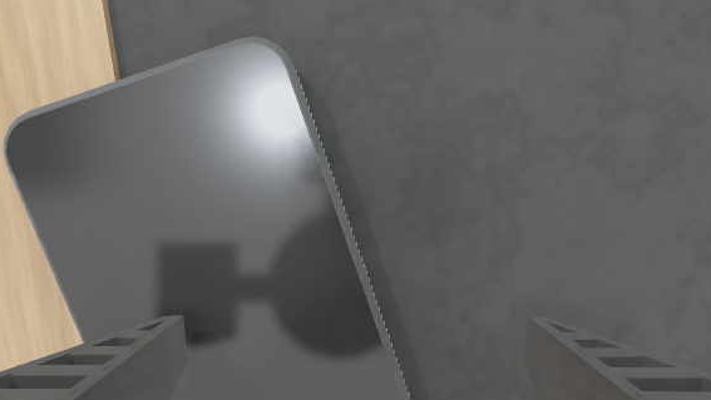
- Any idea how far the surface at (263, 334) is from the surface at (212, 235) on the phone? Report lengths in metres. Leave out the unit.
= 0.027
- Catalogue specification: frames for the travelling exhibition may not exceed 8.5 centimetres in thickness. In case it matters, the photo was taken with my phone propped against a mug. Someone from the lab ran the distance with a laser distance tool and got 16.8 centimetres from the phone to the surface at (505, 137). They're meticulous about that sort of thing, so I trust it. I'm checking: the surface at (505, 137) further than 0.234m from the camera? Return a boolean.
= false
